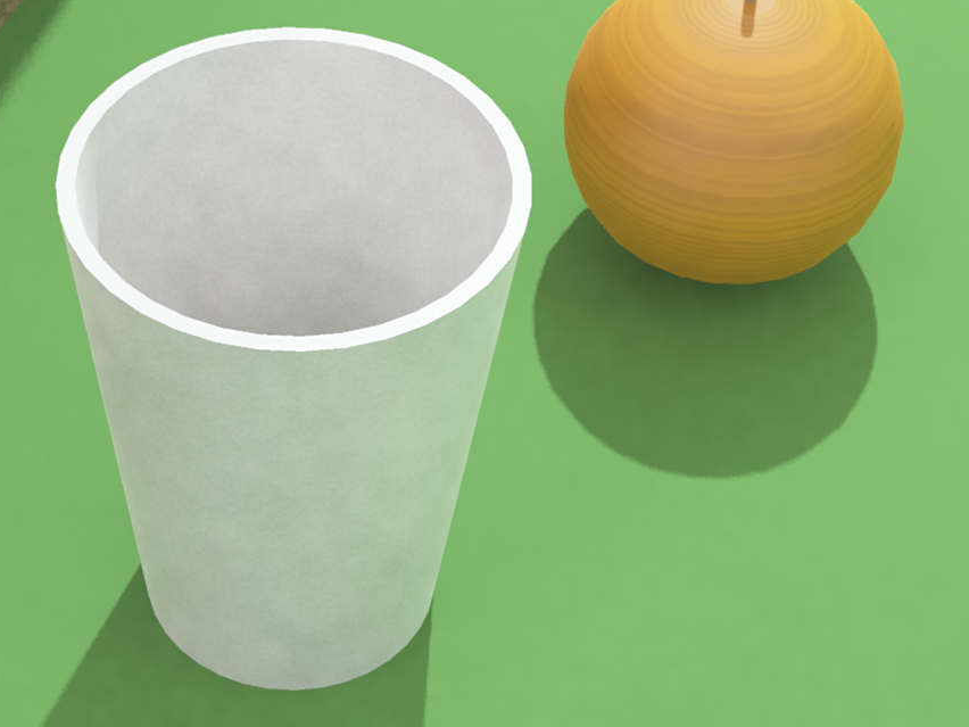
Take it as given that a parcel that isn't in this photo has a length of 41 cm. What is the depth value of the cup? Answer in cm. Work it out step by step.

Physical span: about 11.6 cm
Edge pixels: (178, 647), (333, 31)
Span in pixels = sqrt((333 - 178)^2 + (647 - 31)^2) = 635 px
Focal length: about 2770 px
Distance = focal length * physical span / span in pixels = 2770 * 11.6 / 635 = 50.6 cm
